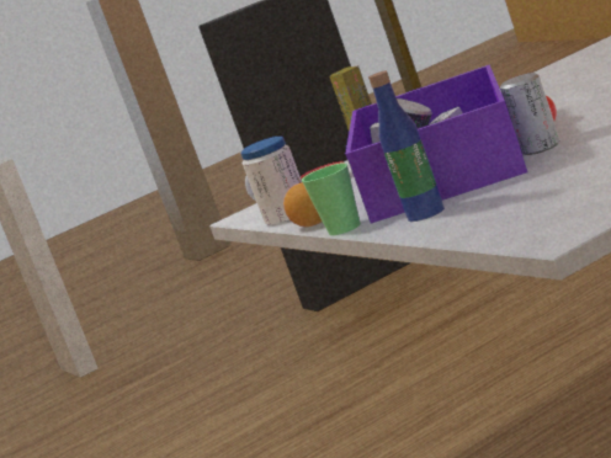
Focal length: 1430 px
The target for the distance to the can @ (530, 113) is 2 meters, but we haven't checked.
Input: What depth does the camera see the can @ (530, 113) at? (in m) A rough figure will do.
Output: 2.3 meters.
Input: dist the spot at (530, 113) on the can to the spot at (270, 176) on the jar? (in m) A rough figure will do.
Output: 0.5 meters.
